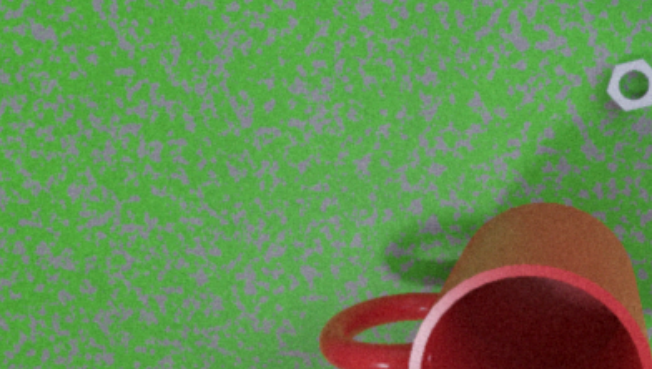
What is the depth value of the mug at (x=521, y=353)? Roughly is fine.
Looks like 15 inches.
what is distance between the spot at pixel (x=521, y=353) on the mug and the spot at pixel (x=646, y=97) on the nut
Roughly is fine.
Around 4 inches, point to point.
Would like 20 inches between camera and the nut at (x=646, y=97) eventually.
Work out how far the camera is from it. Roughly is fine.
14 inches, roughly.
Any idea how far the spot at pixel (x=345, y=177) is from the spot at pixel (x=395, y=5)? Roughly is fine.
Estimated: 3 inches.
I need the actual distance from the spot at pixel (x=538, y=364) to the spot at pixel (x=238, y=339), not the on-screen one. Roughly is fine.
Around 5 inches.
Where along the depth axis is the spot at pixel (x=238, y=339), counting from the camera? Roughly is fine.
Its depth is about 16 inches.
